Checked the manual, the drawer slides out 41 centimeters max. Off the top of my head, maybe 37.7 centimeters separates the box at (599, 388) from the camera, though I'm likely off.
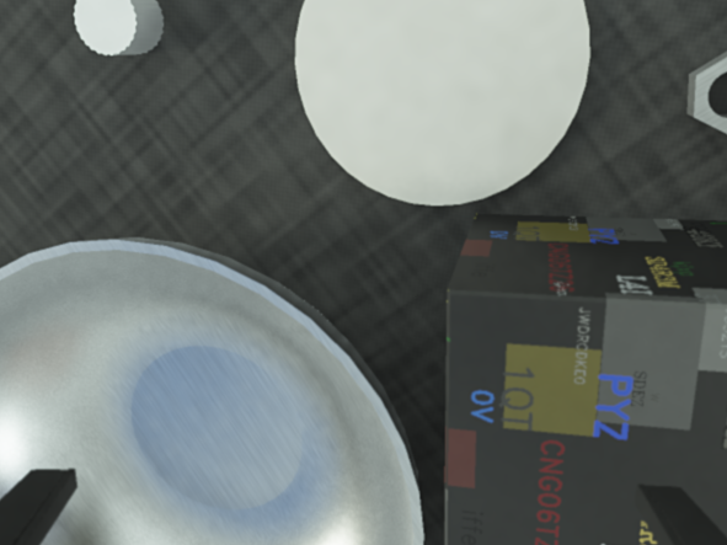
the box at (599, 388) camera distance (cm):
15.4
